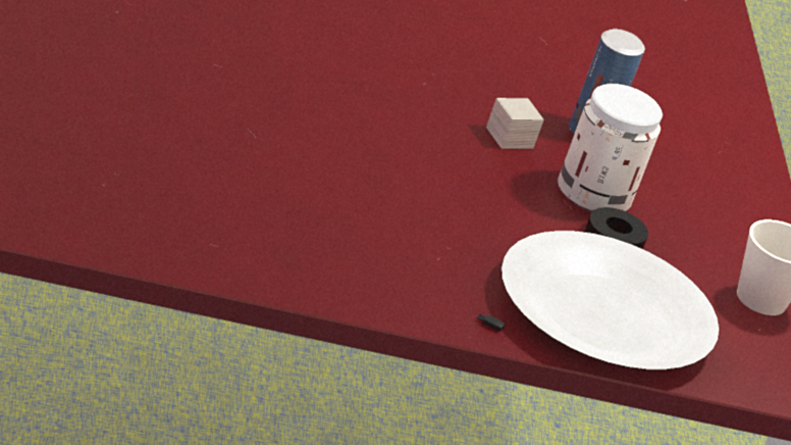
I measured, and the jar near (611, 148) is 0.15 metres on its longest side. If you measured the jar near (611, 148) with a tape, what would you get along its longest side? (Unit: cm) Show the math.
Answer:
Real size = 15.0 cm, as given
There's nothing to calculate: the length is 15.0 cm.
